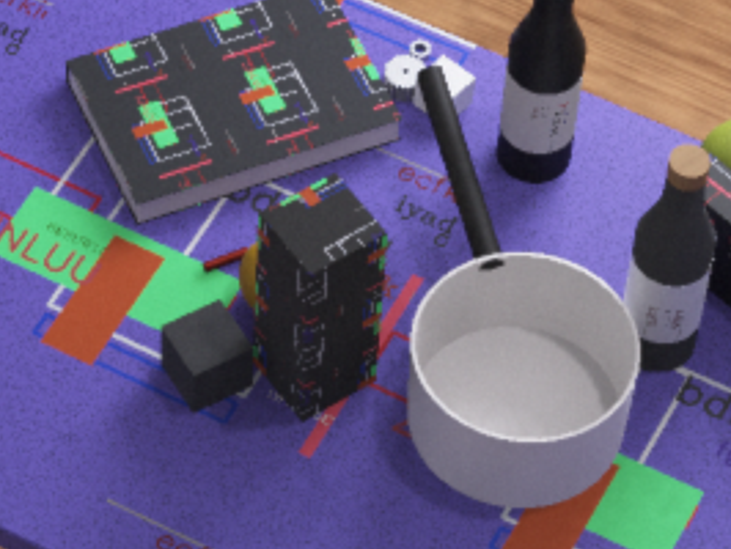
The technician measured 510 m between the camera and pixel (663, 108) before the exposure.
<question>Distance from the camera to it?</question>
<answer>510 m can't be right. It looks like about 3.92 m.</answer>
